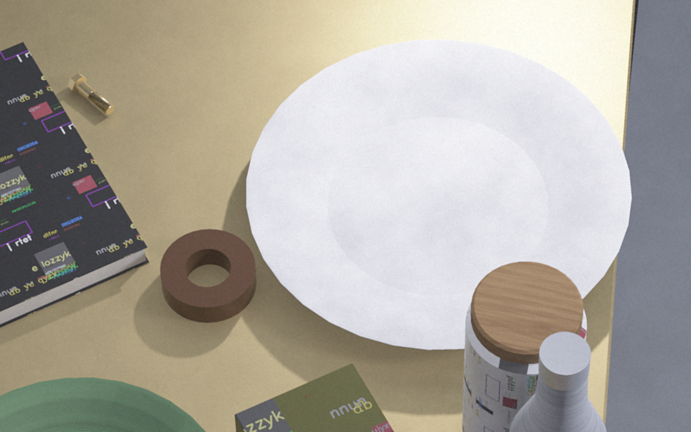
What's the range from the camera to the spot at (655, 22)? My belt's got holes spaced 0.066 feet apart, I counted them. 10.2 feet
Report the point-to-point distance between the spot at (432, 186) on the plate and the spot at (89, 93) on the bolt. 0.9 feet
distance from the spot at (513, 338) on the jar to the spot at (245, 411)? 0.7 feet
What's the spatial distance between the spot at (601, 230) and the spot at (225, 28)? 1.1 feet
